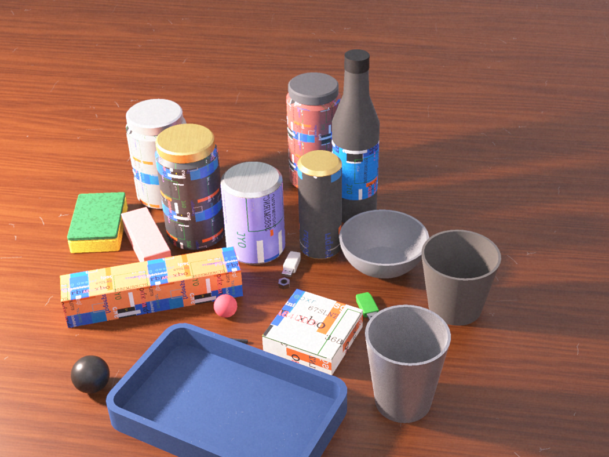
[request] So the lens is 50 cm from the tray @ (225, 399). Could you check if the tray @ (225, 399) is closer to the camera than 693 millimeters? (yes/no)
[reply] yes
